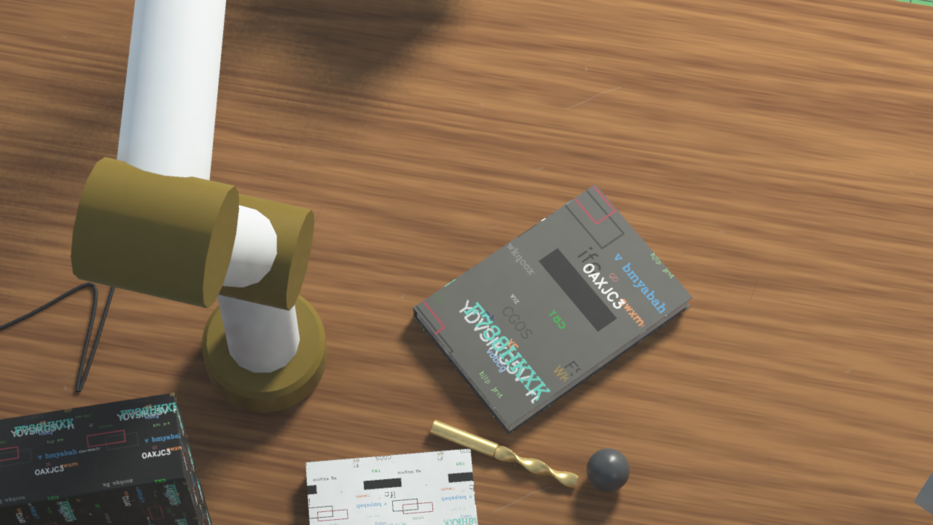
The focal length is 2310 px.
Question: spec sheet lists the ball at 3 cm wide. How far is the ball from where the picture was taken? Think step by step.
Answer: Real size = 3.0 cm (given)
Edge pixels: (586, 470), (629, 470)
Apparent size = 629 − 586 = 43 px
Depth = focal length × real size / apparent size = 2310 × 3.0 / 43 = 161.2 cm
